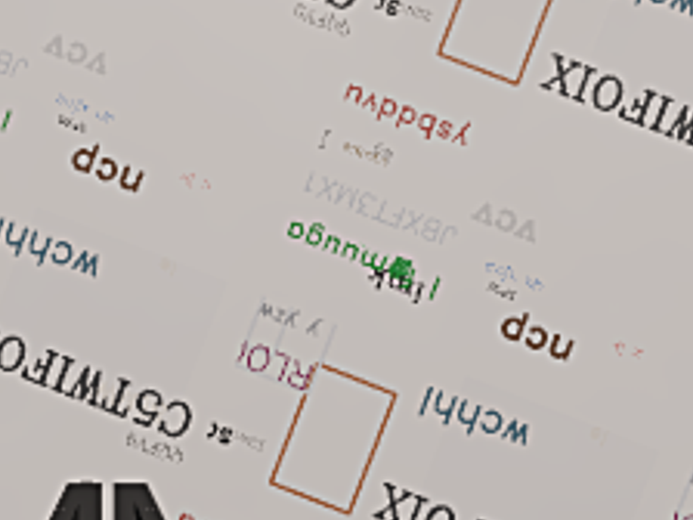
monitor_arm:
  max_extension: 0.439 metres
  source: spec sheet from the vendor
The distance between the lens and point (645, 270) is 0.188 metres.
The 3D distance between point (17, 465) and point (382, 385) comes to 0.047 metres.
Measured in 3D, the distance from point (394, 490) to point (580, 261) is 0.037 metres.
